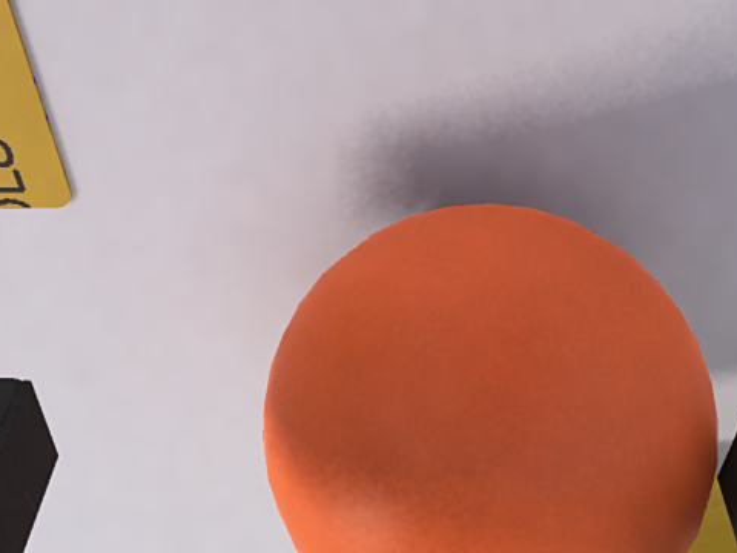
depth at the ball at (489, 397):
10.3 cm
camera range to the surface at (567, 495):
10.3 cm
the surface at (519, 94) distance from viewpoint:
13.6 cm
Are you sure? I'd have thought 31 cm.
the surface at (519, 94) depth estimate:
13.6 cm
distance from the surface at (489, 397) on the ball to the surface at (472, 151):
5.2 cm
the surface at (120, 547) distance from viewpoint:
22.4 cm
